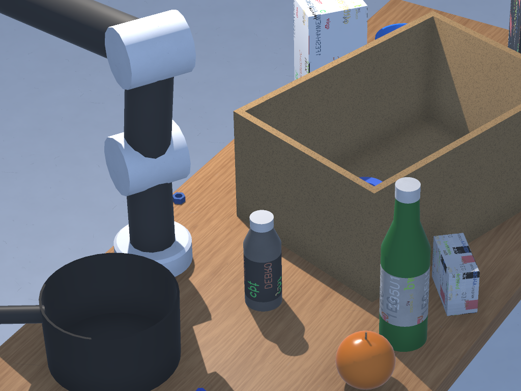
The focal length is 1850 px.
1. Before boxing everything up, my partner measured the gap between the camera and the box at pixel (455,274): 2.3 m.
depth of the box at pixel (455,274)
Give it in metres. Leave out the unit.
2.3
